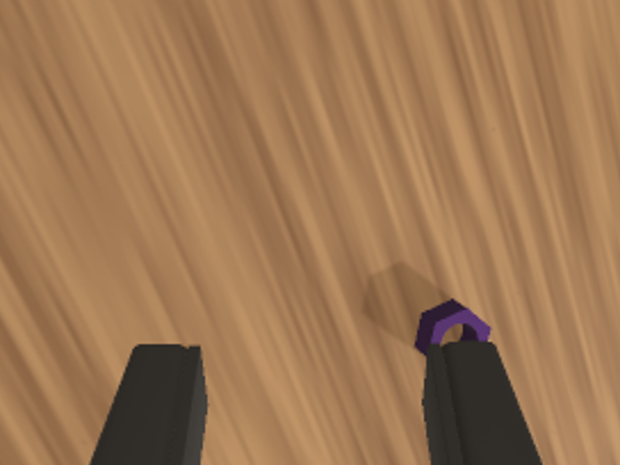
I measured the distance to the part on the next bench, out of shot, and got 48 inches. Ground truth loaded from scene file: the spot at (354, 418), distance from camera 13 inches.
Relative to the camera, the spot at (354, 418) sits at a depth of 13 inches.
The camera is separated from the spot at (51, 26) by 10 inches.
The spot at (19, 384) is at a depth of 11 inches.
